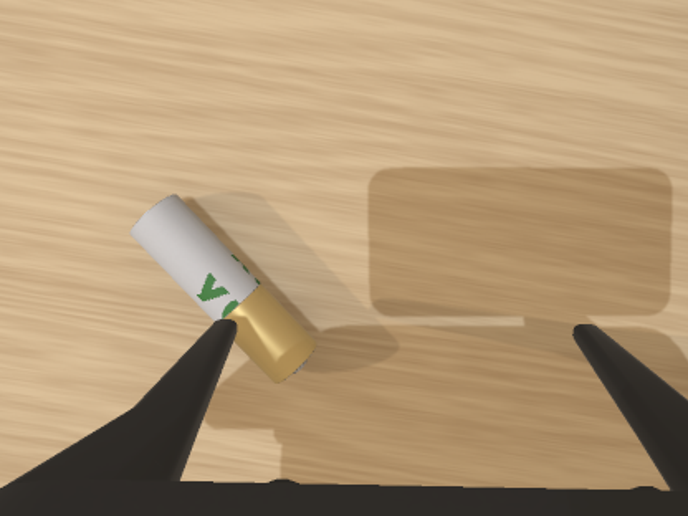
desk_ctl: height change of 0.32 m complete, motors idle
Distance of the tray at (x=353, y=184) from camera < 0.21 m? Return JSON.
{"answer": true}
